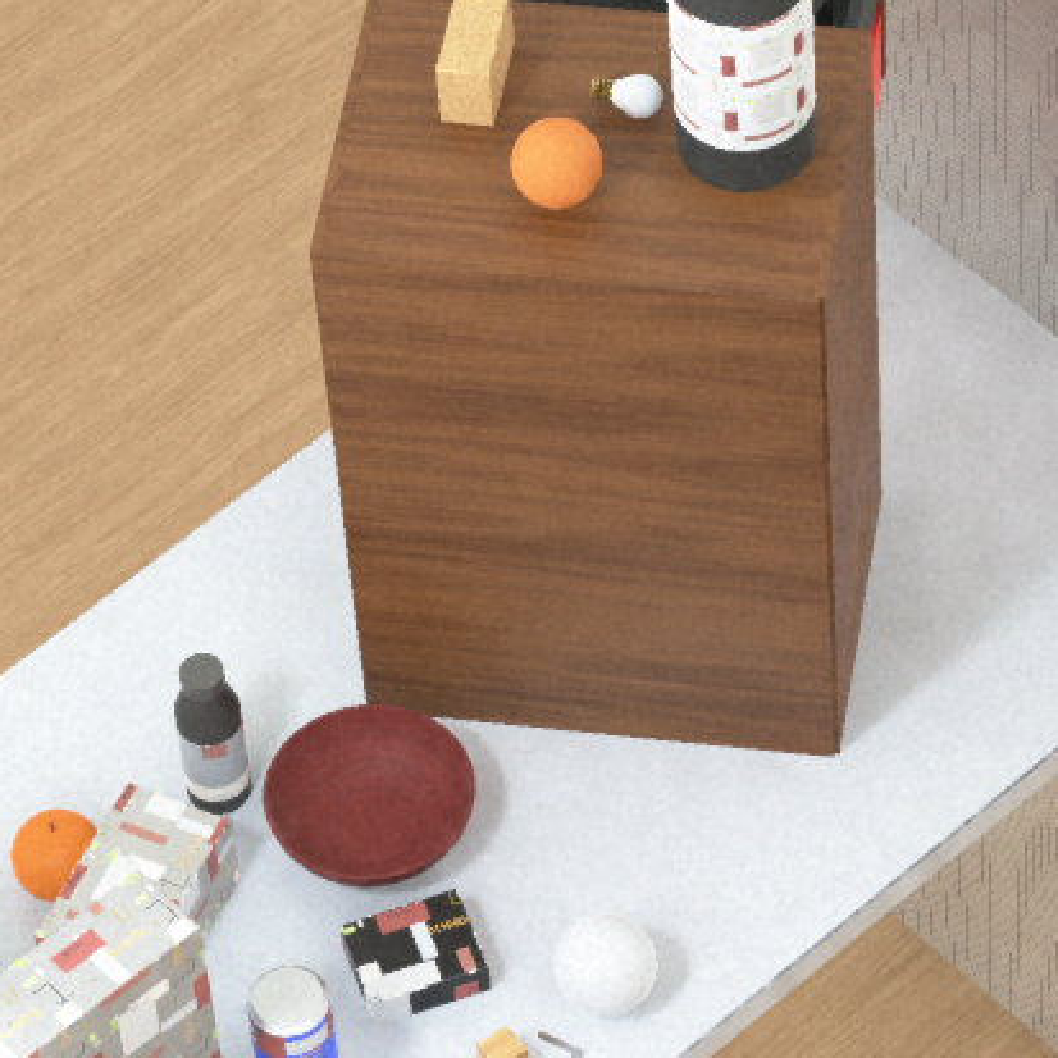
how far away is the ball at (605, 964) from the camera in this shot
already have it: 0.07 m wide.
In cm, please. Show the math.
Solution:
Actual size ≈ 7.0 cm (from the question)
Endpoints: (557, 965), (654, 965)
Apparent size = 654 - 557 = 97 px
Focal length ≈ 6830 px
Distance = focal length × actual size / apparent size = 6830 × 7.0 / 97 = 492.9 cm
